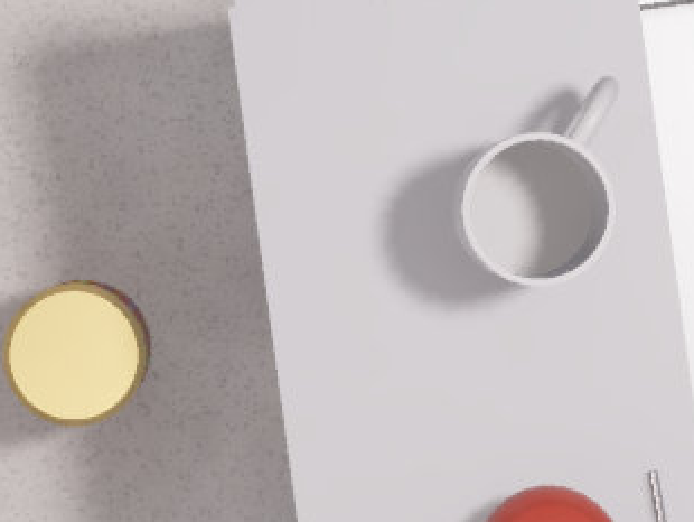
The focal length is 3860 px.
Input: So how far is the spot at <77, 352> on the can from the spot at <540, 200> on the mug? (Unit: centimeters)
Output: 29 cm
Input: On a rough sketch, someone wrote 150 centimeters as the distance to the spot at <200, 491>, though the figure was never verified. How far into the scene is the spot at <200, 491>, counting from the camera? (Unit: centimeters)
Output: 210 cm
